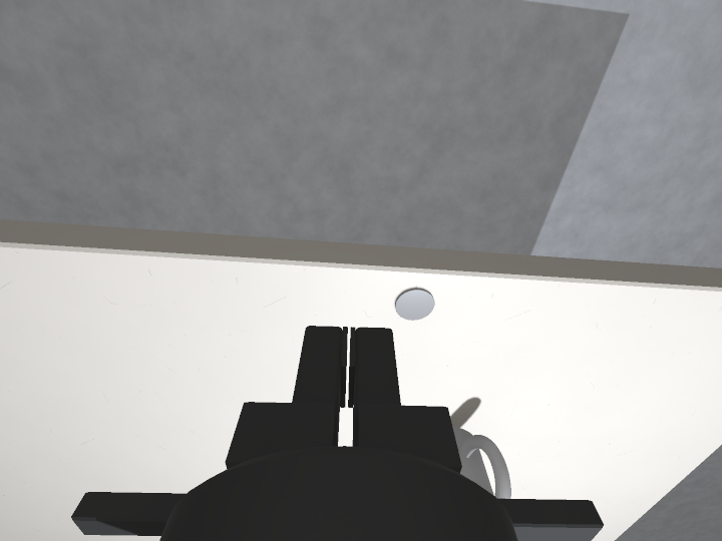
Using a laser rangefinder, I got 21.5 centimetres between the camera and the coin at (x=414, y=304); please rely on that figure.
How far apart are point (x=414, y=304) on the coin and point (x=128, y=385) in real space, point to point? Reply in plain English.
Straight line: 20.1 centimetres.
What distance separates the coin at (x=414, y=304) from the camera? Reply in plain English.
The answer is 21.5 centimetres.
